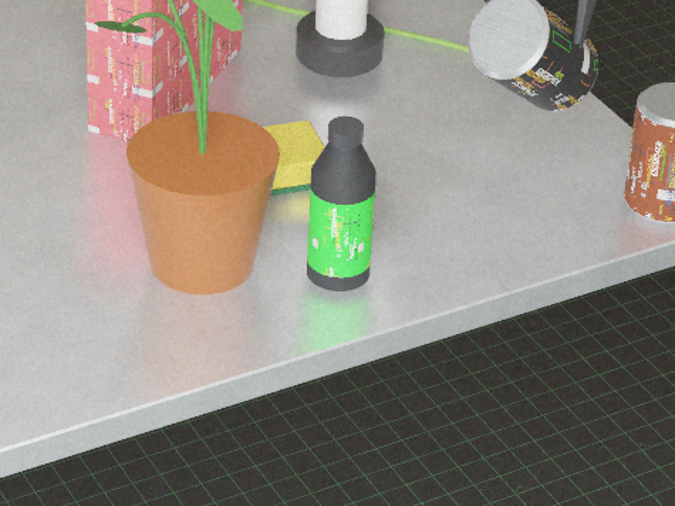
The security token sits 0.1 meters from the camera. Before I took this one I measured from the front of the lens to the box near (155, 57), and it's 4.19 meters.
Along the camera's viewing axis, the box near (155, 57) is 4.19 meters out.
